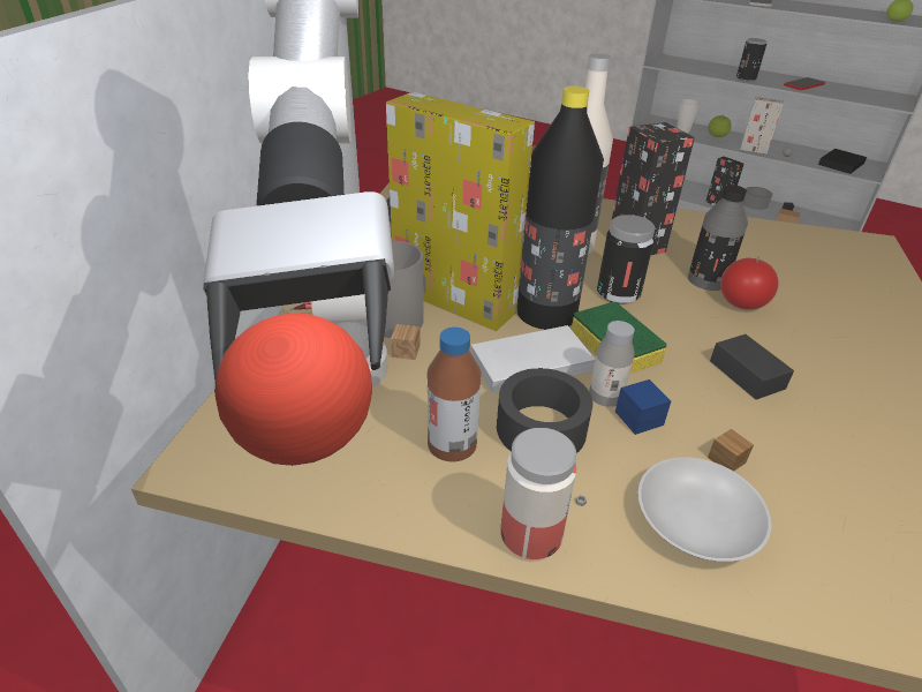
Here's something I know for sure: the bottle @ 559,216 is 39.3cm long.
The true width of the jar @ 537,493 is 7.1cm.
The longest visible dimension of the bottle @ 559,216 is 39.3cm.
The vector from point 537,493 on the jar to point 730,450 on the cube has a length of 33.3cm.
